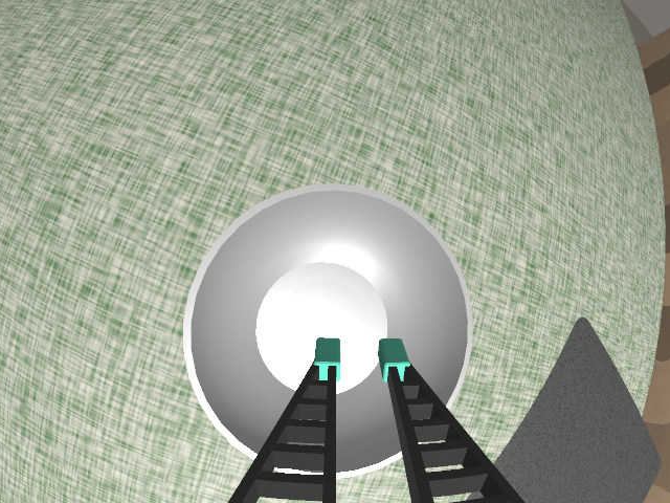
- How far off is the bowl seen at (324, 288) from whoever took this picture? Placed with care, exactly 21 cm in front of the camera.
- 21 cm
